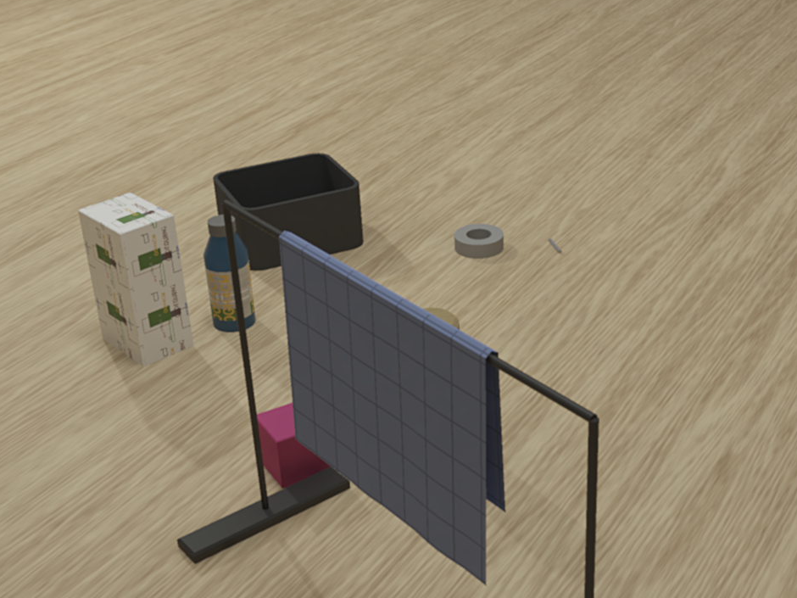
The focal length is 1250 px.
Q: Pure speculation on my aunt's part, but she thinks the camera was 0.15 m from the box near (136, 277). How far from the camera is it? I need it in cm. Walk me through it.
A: Real span: about 18.2 cm
Endpoints: (122, 195), (154, 361)
Span in pixels = sqrt((154 - 122)^2 + (361 - 195)^2) = 169 px
Depth = focal length * real span / span in pixels = 1250 * 18.2 / 169 = 134.6 cm
